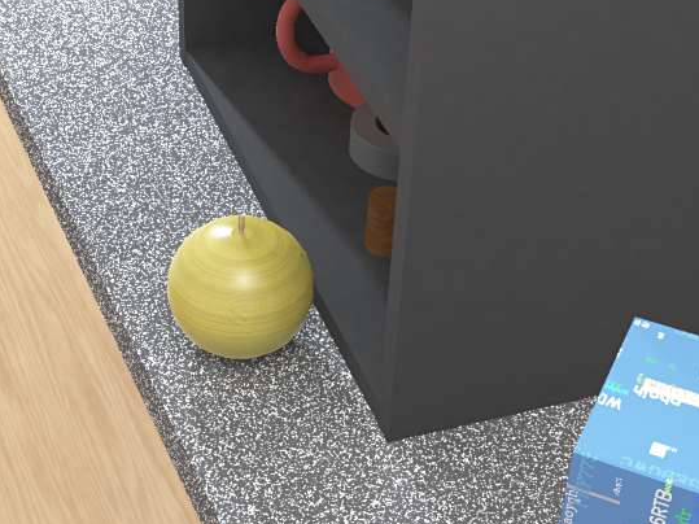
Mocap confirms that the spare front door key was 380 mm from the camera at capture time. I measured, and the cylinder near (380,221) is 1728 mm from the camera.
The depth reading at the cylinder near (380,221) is 1728 mm.
